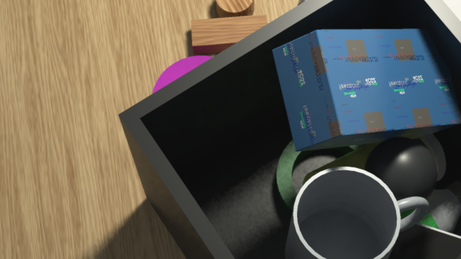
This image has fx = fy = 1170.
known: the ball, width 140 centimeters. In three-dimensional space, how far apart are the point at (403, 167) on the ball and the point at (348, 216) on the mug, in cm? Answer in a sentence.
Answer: They're about 7.3 centimeters apart.
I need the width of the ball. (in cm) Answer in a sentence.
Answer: 140 centimeters can't be right. It looks like about 6.4 centimeters.
